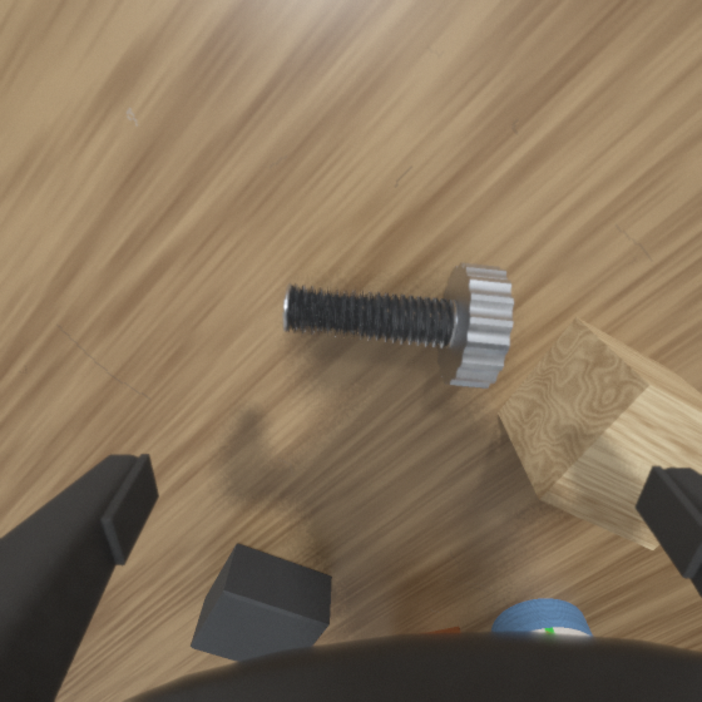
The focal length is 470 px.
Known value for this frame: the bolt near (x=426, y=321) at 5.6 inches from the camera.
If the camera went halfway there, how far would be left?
2.8 inches
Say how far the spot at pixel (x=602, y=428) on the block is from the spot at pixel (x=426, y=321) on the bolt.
about 2.3 inches
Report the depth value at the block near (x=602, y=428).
about 5.3 inches
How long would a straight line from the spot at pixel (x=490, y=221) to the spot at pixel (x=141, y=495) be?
about 5 inches
